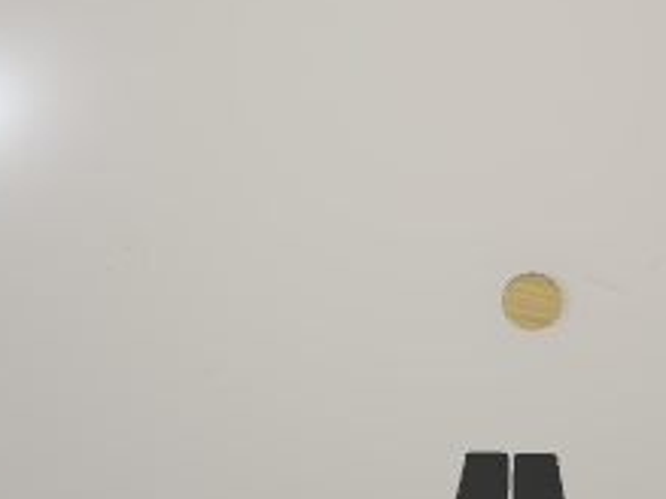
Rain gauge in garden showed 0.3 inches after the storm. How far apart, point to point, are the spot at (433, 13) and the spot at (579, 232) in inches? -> 3
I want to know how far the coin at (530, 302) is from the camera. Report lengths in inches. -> 7.3
